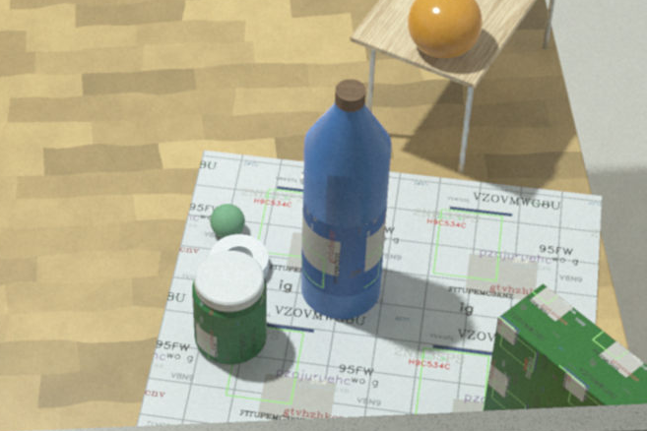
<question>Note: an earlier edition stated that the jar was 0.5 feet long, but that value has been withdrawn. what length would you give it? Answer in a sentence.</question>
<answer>The overall length of the jar works out to 0.4 feet.</answer>
